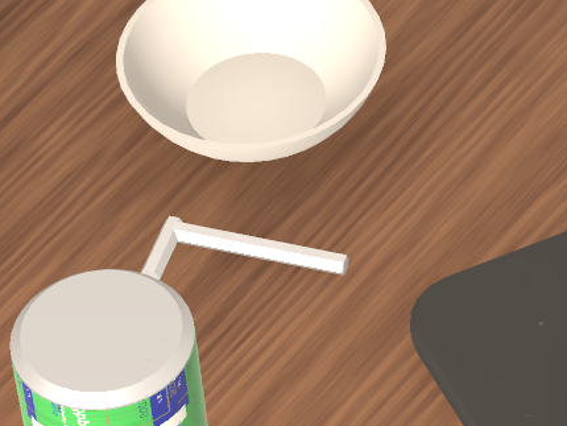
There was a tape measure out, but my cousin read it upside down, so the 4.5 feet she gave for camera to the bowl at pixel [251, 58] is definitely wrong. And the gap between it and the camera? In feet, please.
The bowl at pixel [251, 58] has a depth from the camera of 5.3 feet.

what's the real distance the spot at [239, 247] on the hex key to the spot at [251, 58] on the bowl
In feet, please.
In the real scene, the spot at [239, 247] on the hex key and the spot at [251, 58] on the bowl are separated by 0.4 feet, point to point.

